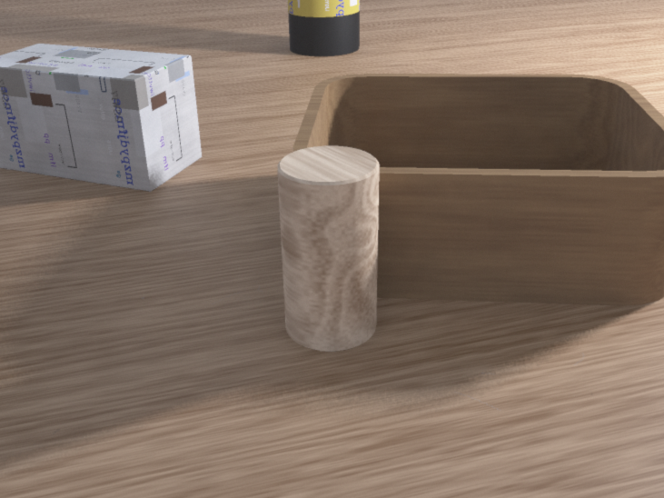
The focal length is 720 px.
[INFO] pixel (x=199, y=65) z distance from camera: 0.729 m
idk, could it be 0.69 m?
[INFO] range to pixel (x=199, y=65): 0.729 m
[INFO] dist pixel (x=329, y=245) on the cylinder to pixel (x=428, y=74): 0.208 m
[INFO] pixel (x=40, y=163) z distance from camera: 0.473 m
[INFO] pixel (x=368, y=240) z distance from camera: 0.284 m
